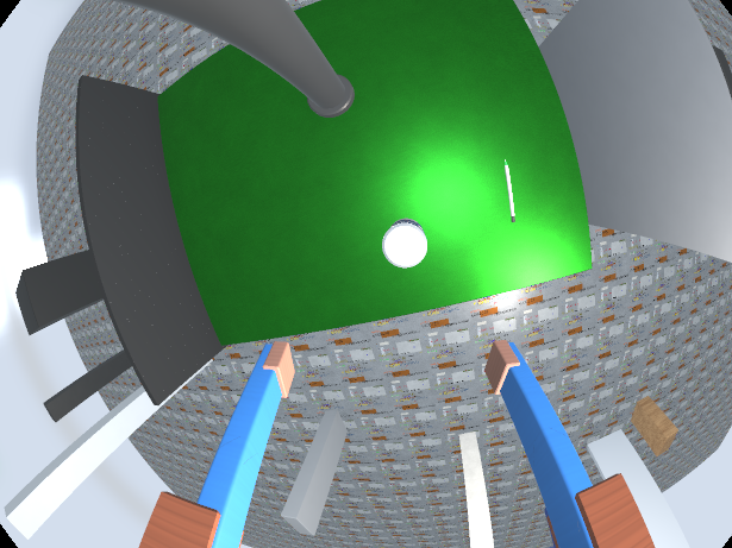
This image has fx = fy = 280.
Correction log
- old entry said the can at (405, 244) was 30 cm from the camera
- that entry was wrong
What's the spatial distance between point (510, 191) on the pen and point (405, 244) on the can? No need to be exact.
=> 24 cm or so.
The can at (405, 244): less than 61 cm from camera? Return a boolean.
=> True
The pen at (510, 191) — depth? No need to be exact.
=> That's 45 cm.
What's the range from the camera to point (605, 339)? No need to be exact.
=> Around 109 cm.
